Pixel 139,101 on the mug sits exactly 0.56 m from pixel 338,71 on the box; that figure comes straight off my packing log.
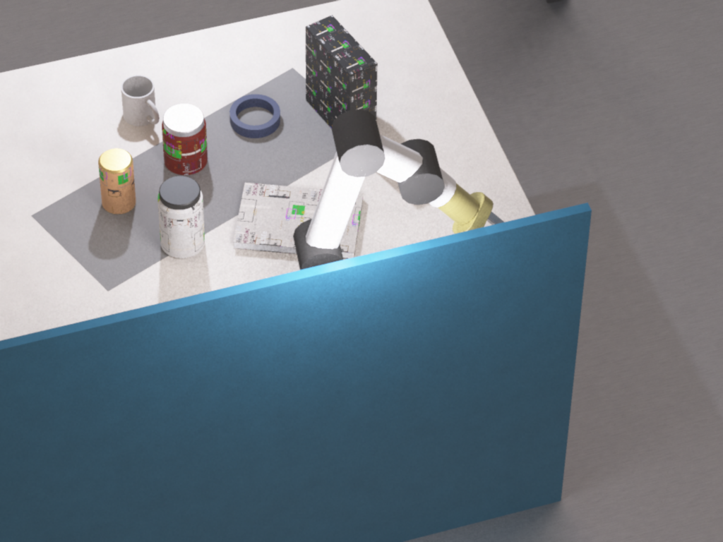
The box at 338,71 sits 7.19 m from the camera.
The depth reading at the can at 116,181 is 7.07 m.
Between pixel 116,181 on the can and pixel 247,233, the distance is 0.37 m.
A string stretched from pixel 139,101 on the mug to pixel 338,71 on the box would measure 0.56 m.
